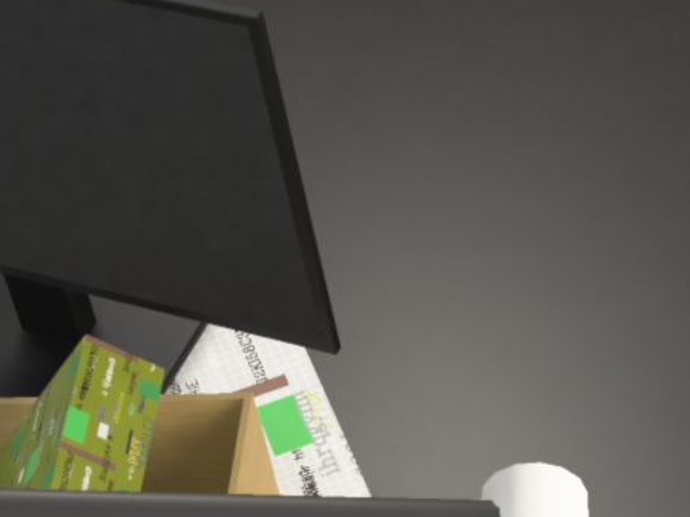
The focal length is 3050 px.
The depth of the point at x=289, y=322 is 2.22 m.
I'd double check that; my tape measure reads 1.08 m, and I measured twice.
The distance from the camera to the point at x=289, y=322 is 1.08 m.
